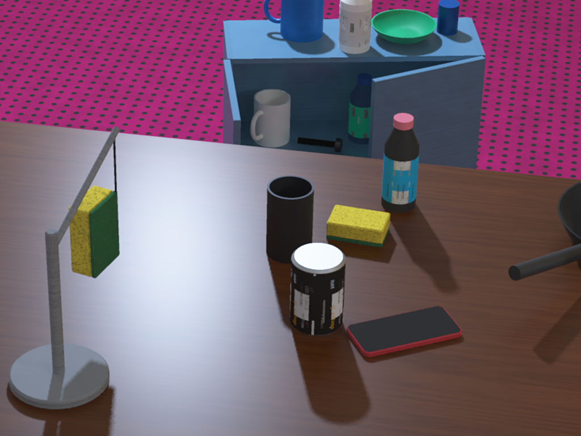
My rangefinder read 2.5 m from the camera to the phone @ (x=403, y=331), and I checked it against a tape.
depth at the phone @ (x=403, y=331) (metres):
2.5
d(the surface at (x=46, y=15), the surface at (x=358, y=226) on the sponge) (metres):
3
